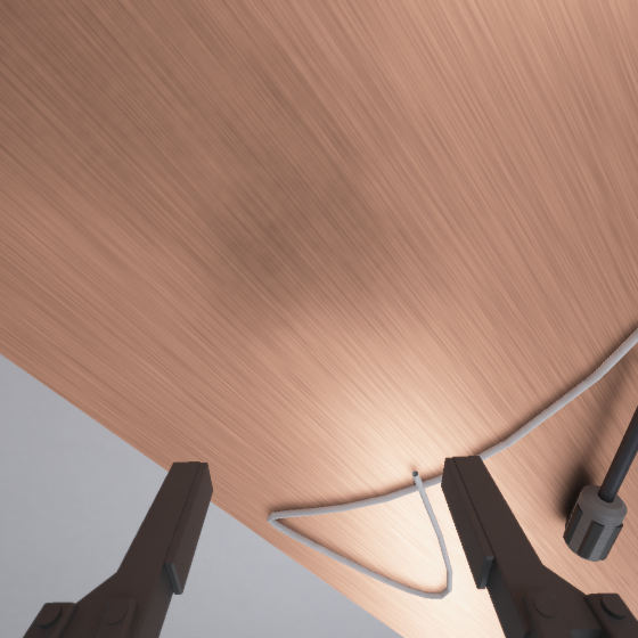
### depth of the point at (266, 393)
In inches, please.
7.4 in

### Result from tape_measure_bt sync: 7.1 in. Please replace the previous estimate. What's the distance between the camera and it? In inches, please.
7.1 in

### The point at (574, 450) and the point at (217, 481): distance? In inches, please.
7.5 in

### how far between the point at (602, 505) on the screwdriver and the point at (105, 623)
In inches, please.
8.9 in

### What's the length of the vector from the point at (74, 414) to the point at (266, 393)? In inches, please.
56.6 in

